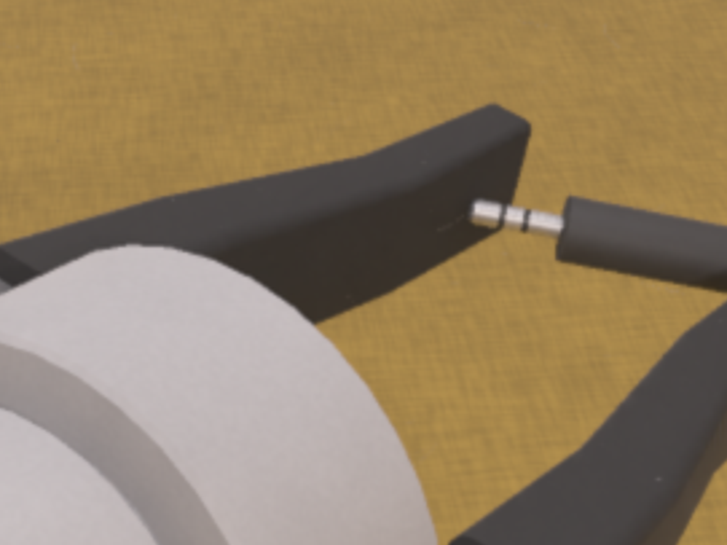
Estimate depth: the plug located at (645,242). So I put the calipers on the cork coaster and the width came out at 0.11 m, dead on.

0.313 m.

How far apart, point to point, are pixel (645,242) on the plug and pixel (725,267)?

0.012 m.

